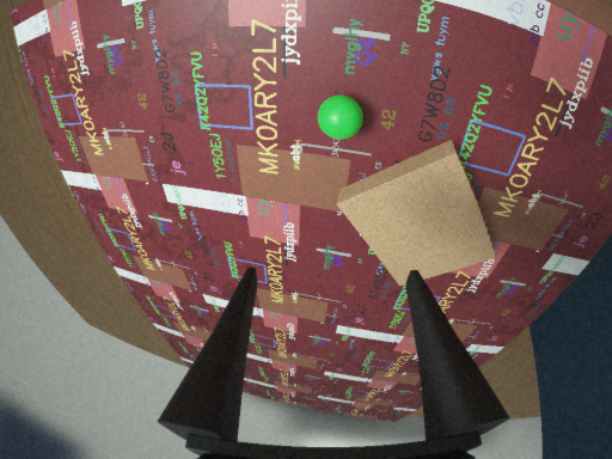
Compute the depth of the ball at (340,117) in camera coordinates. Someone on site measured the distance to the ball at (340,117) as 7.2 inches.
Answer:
7.2 inches
